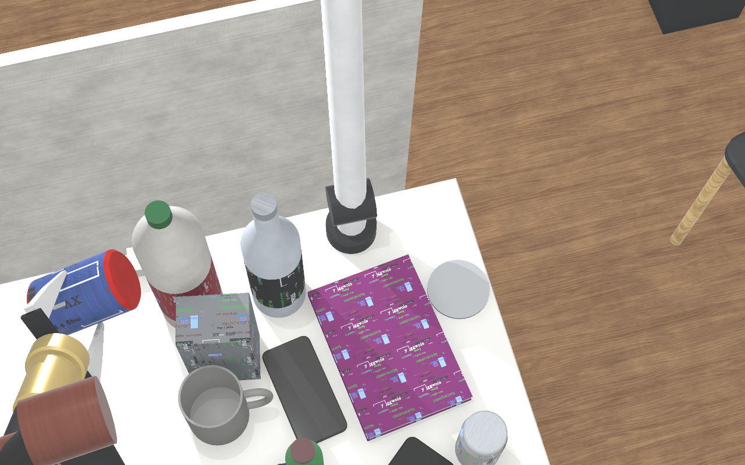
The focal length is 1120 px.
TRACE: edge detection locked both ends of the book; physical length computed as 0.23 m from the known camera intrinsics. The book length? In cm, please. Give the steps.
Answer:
Real span = 23.0 cm (your figure)
So the length is 23.0 cm.
